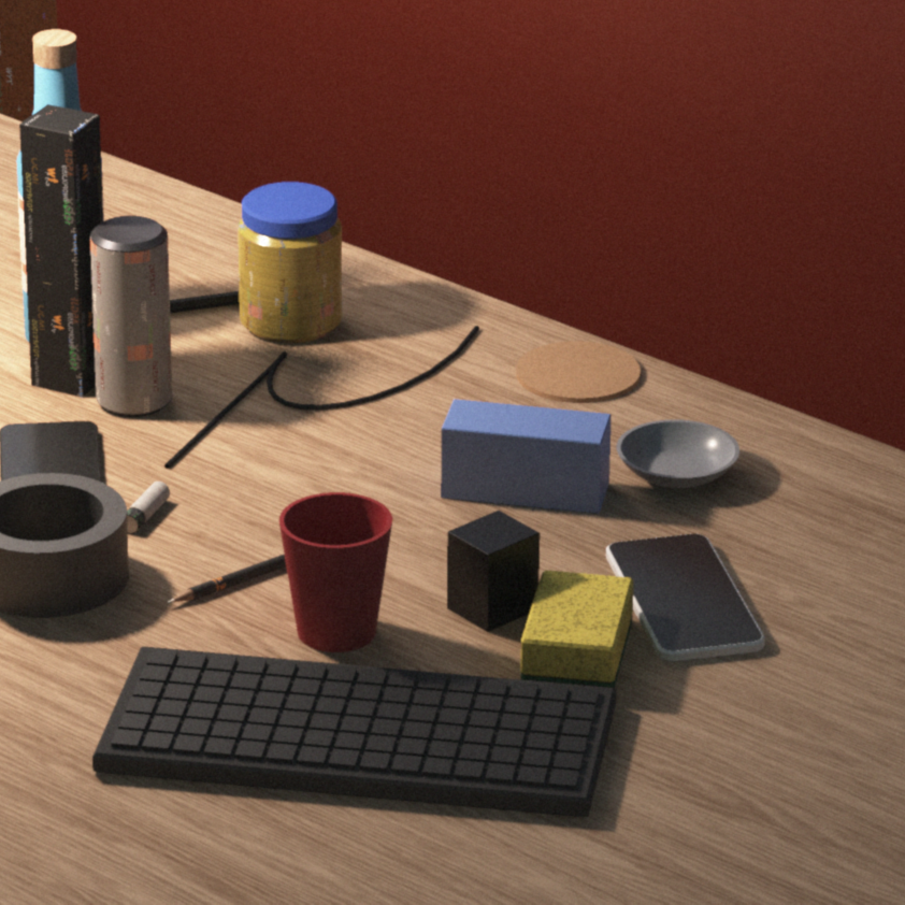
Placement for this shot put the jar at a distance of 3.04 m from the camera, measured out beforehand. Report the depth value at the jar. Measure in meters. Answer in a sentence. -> It's 3.04 m, as stated.
